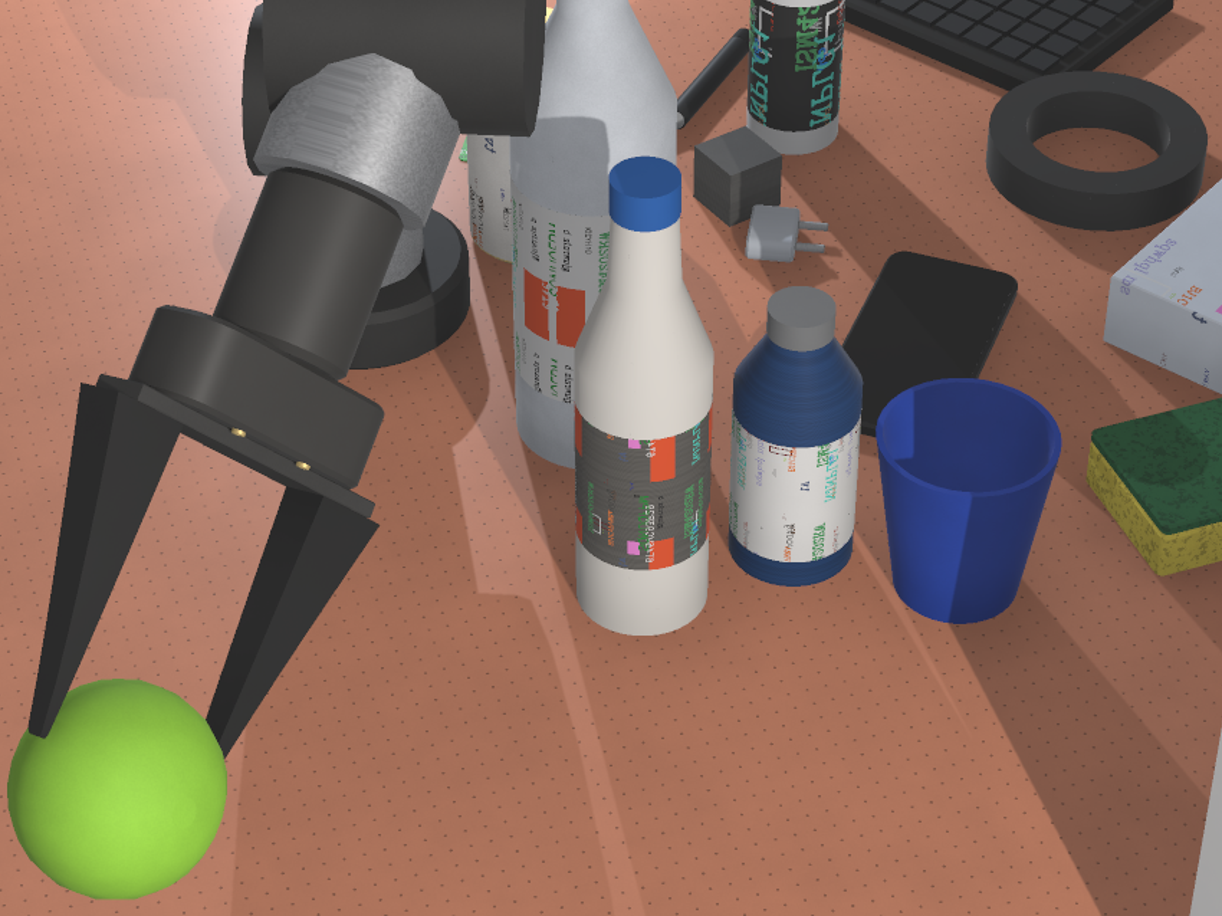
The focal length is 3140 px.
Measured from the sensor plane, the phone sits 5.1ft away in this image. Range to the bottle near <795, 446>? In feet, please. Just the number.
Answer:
4.5
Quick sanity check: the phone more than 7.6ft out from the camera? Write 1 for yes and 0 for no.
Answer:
0
